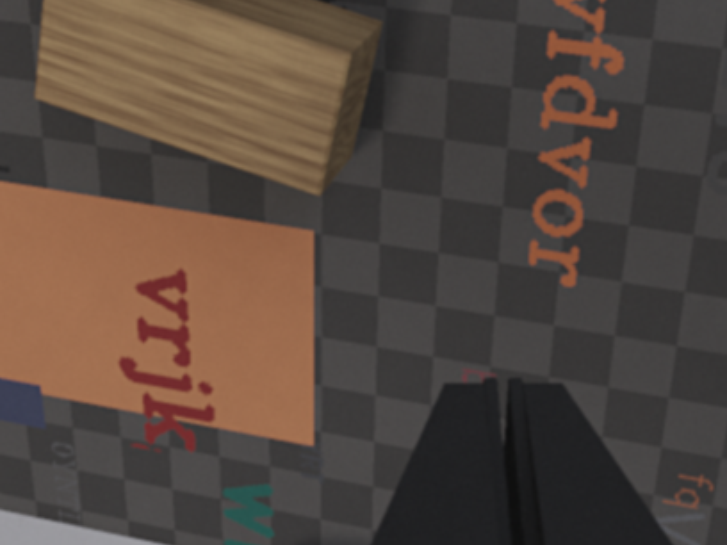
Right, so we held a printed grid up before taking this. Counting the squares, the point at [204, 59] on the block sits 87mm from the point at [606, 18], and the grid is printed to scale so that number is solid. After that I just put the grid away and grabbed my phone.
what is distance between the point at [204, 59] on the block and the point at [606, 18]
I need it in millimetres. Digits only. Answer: 87
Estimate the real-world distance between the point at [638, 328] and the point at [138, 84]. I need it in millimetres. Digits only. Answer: 129
